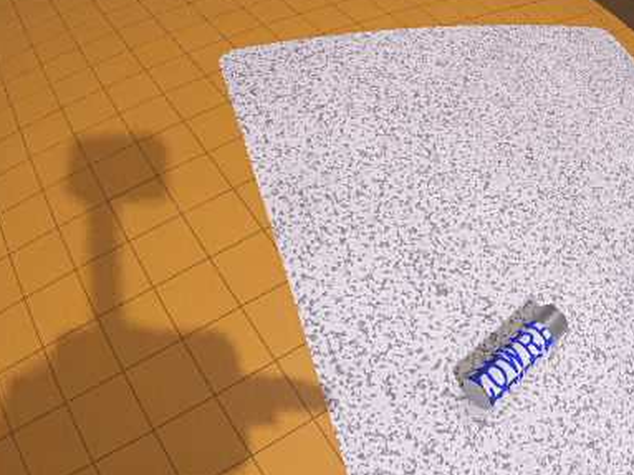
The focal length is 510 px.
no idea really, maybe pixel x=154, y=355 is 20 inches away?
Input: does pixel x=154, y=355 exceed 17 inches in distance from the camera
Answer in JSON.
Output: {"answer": false}
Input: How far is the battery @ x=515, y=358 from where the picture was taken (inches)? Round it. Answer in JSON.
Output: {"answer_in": 10}
